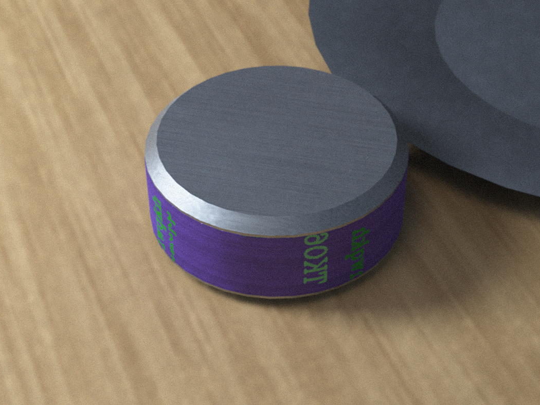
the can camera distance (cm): 36.9
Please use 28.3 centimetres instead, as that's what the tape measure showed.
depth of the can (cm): 28.3
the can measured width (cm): 6.3
